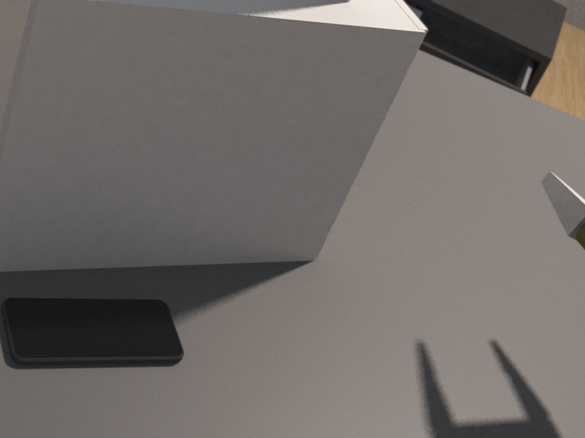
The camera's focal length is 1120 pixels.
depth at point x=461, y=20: 91.5in.
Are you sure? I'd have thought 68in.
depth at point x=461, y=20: 91.5in.
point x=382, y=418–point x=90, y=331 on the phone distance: 10.3in.
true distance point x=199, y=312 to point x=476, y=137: 22.4in.
